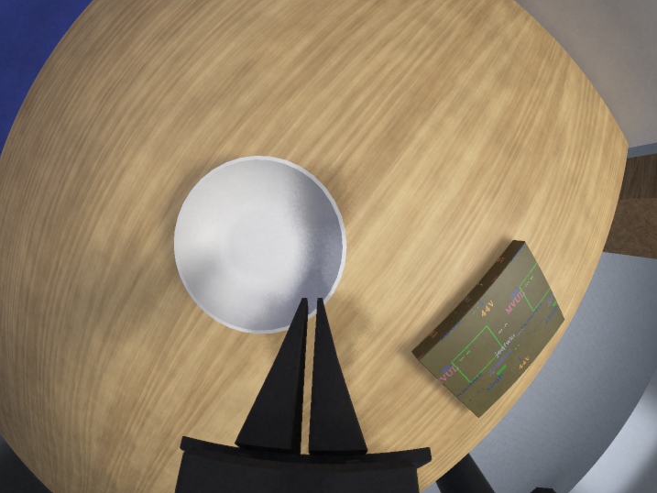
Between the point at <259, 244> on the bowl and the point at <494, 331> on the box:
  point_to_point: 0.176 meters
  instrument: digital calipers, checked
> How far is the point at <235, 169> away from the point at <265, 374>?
0.14 meters
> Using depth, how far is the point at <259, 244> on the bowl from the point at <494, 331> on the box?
0.176 meters
